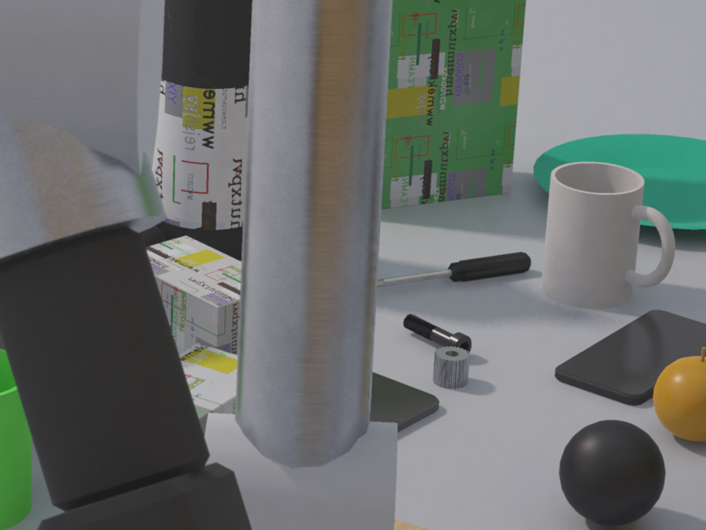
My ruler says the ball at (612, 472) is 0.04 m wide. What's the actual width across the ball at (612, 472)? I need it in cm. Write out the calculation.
Actual size ≈ 4.0 cm (given)
There's nothing to calculate: the width is 4.0 cm.
